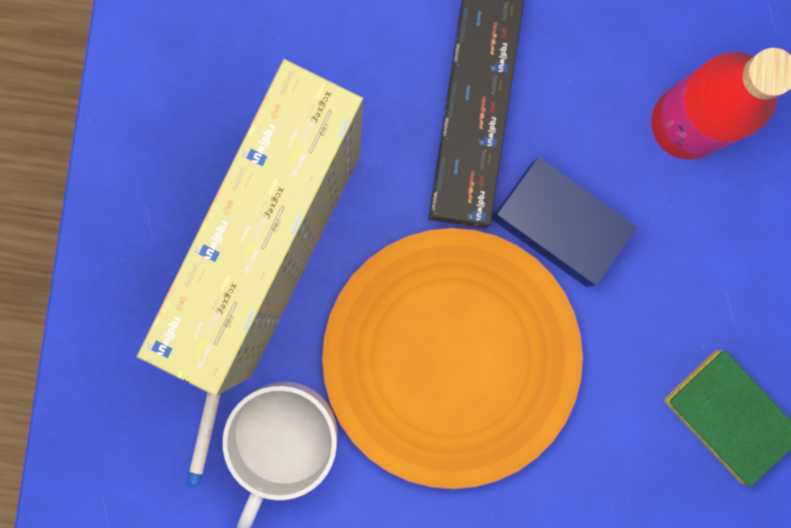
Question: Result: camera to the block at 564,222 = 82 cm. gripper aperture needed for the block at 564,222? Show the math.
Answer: Depth = 82.0 cm (your figure)
Endpoints: (541, 255), (587, 191)
Apparent size = sqrt((587 - 541)^2 + (255 - 191)^2) = 79 px
Focal length ≈ 1450 px
Physical size = depth * apparent size / focal length = 82.0 * 79 / 1450 = 4.5 cm
